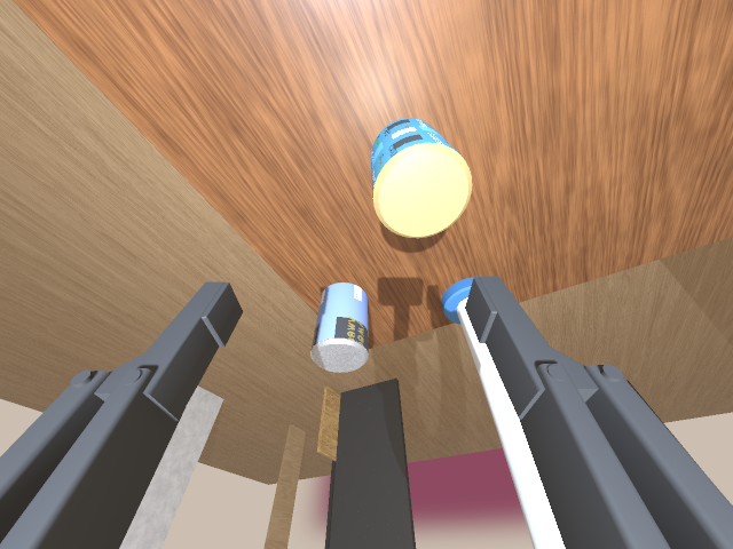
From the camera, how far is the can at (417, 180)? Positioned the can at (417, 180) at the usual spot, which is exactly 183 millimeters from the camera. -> 183 millimeters
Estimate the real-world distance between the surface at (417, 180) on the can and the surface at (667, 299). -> 2525 millimeters
